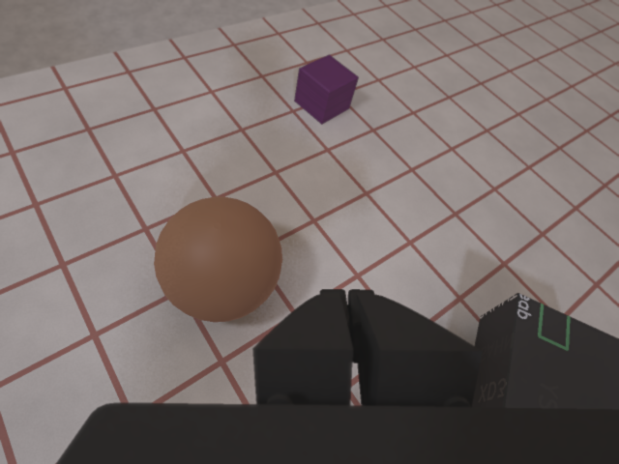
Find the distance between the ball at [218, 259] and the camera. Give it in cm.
17.3
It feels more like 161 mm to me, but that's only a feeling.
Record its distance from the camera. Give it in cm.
17.3
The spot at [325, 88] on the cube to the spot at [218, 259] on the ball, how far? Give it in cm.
18
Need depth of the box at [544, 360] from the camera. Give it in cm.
19.5
